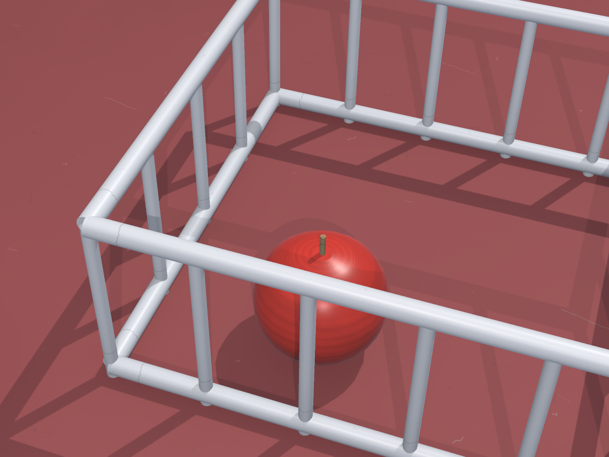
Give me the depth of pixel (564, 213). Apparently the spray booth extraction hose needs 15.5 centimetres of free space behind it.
54.3 centimetres
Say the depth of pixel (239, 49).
51.8 centimetres
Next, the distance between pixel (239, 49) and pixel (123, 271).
12.4 centimetres
